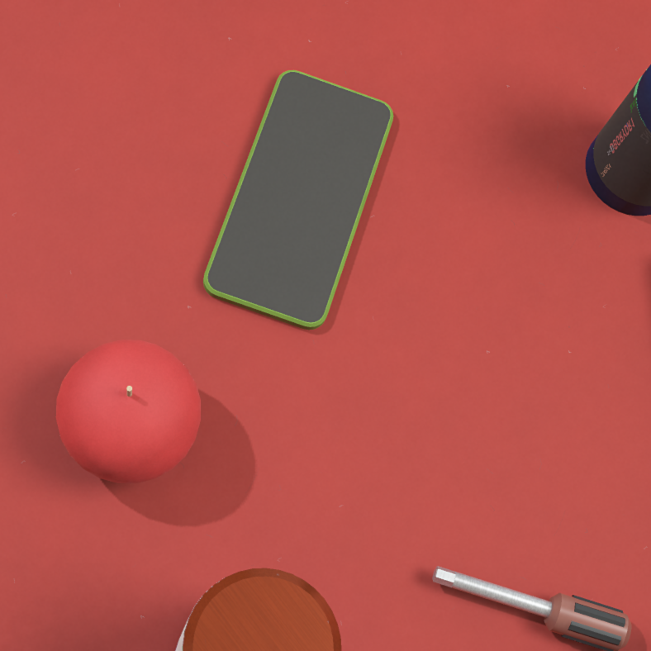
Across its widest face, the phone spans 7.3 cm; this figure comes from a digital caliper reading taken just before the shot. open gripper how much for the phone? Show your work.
Physical span ≈ 7.3 cm (from the question)
Answer: 7.3 cm
